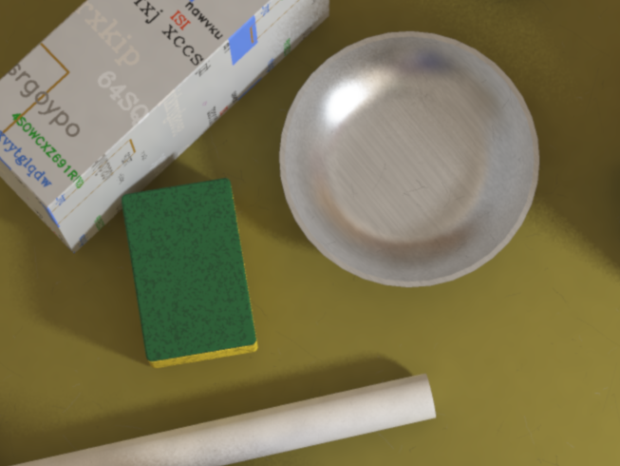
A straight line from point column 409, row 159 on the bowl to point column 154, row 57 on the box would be 0.2 meters long.
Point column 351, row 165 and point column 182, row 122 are 0.11 meters apart.
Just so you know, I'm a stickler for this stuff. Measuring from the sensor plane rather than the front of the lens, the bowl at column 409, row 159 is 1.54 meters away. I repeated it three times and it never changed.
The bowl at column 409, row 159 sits 1.54 meters from the camera.
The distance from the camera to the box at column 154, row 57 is 1.4 meters.
